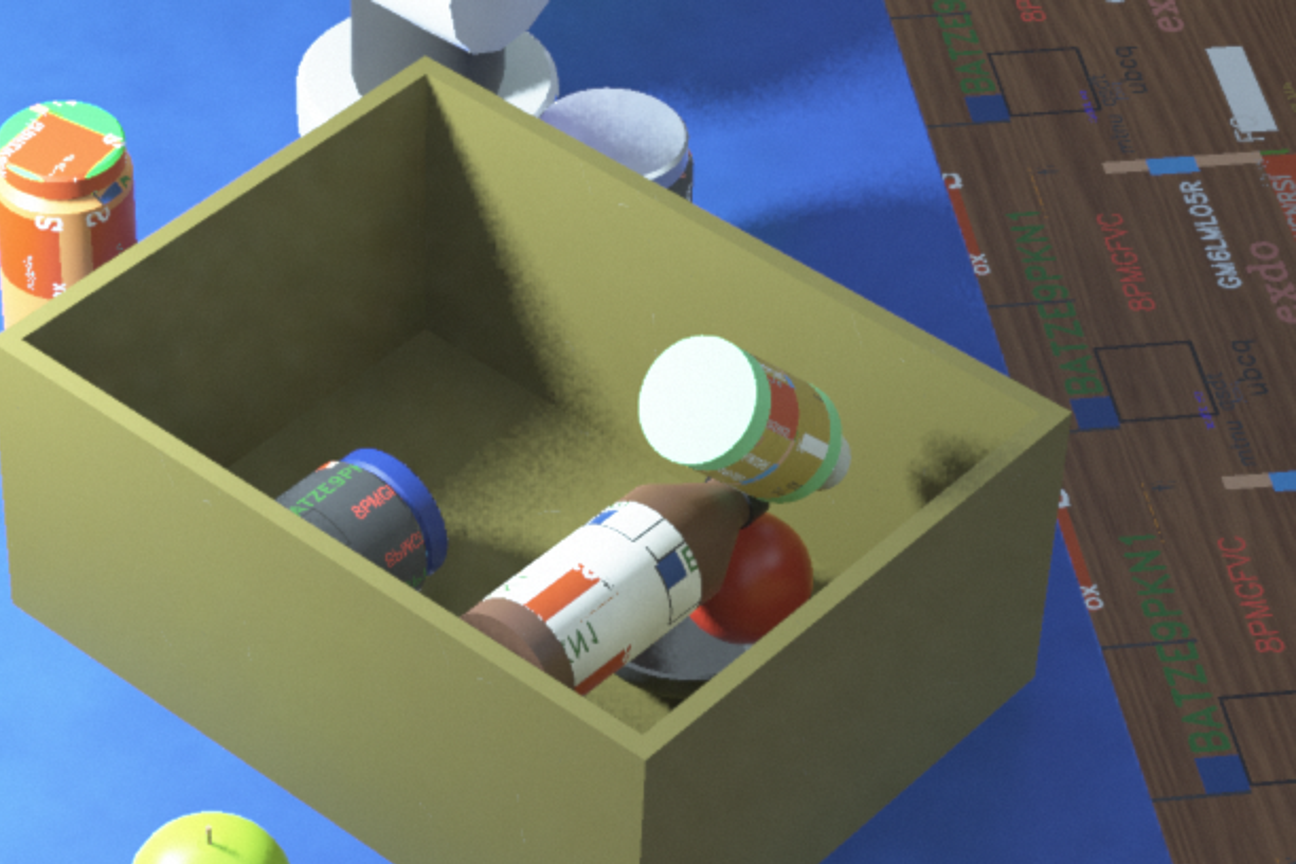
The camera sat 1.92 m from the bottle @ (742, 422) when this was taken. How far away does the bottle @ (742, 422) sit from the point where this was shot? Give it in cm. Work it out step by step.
Distance from the camera = 192.0 cm, as given
No estimate is needed, so the answer is 192.0 cm.
